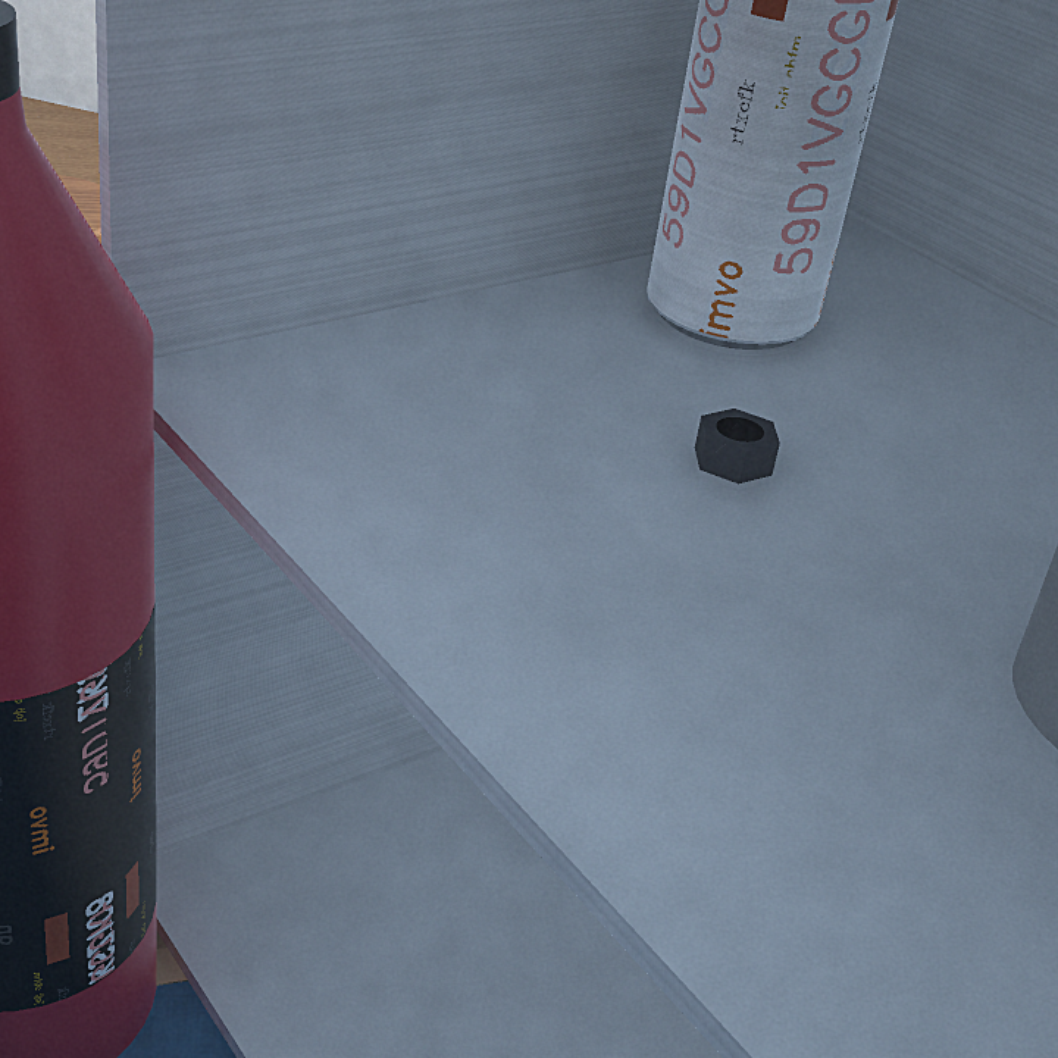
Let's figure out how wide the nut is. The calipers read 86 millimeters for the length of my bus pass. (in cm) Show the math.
Depth ≈ 42.4 cm
Endpoints: (697, 436), (776, 455)
Size in pixels = √((776 - 697)² + (455 - 436)²) = 81 px
Focal length ≈ 1630 px
True size = depth · size in pixels / focal length = 42.4 · 81 / 1630 = 2.1 cm
